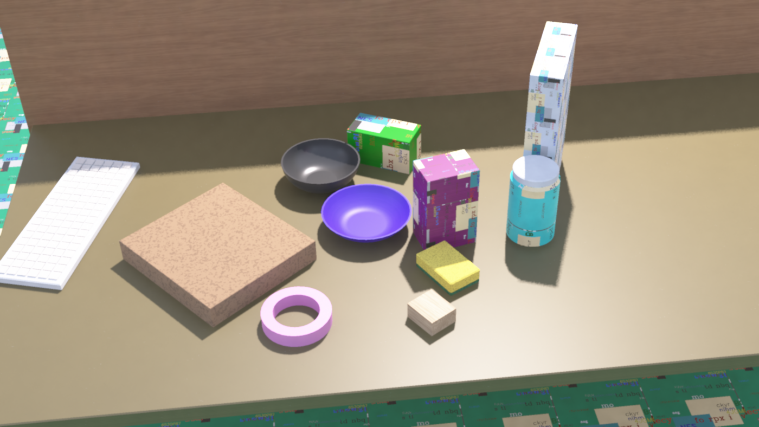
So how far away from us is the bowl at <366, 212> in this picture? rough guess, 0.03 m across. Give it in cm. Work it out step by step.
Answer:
True size ≈ 16.0 cm
Opposite edges: (321, 213), (411, 213)
Size in pixels = 411 − 321 = 90 px
Focal length ≈ 1010 px
Distance = focal length × true size ÷ size in pixels = 1010 × 16.0 ÷ 90 = 179.6 cm
